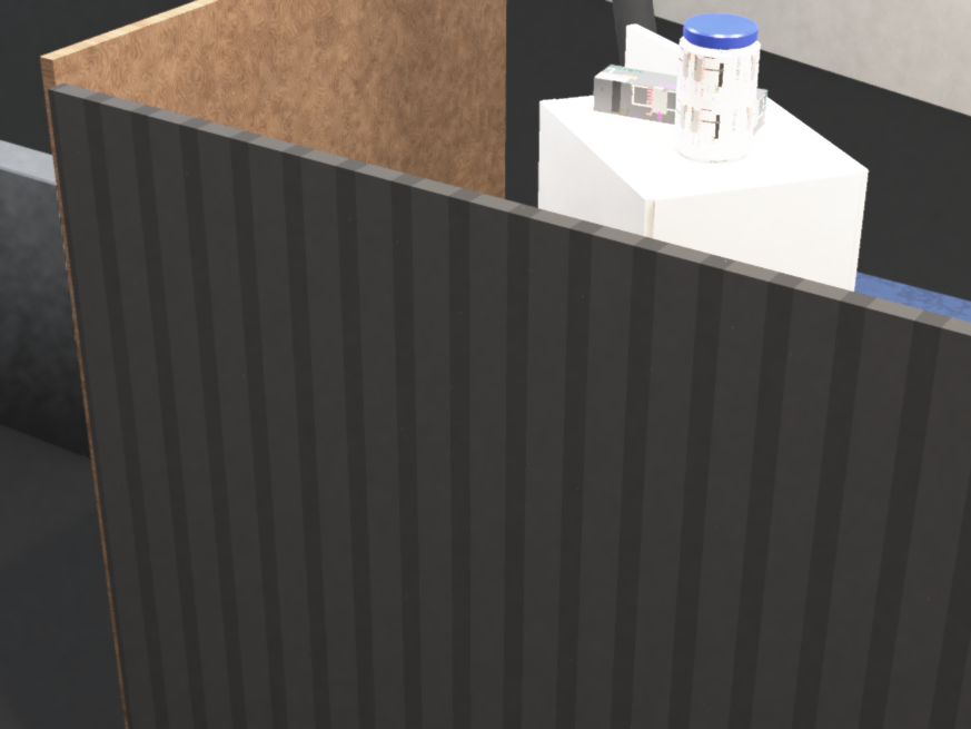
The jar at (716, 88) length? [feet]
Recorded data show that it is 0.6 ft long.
The span of the jar at (716, 88) along its longest direction is 0.6 ft.
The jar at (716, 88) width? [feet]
The span of the jar at (716, 88) from edge to edge is 0.3 ft.
